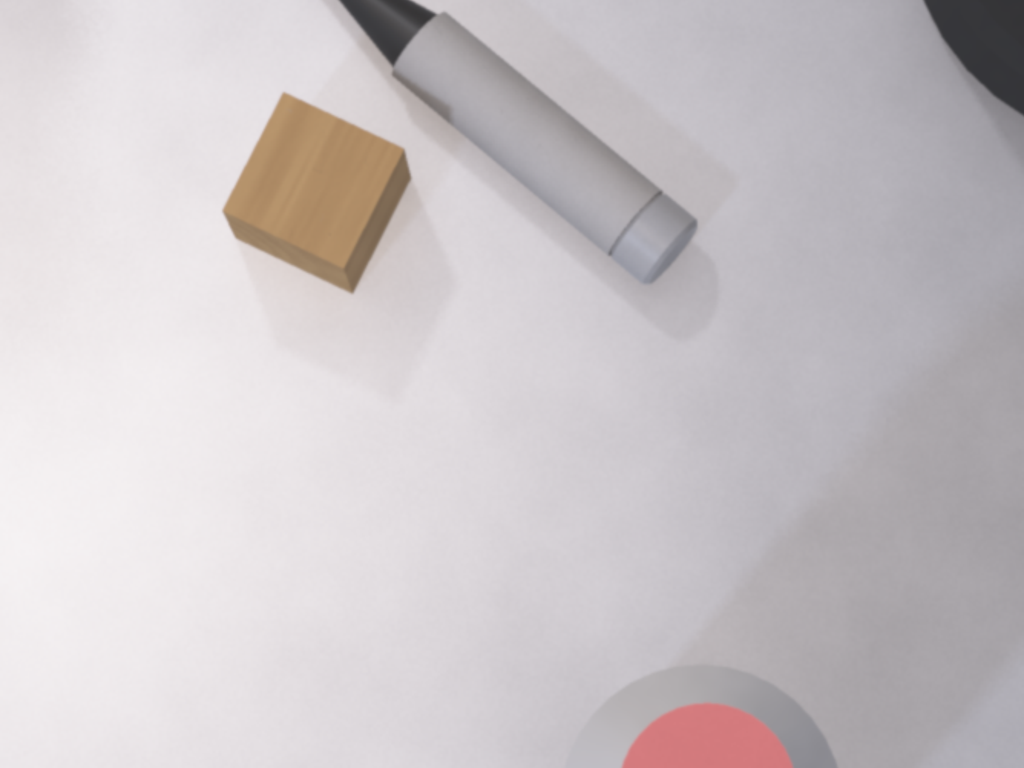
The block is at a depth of 772 millimetres.
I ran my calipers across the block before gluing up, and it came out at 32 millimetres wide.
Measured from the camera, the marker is 781 millimetres away.
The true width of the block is 32 millimetres.
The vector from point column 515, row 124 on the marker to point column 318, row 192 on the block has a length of 45 millimetres.
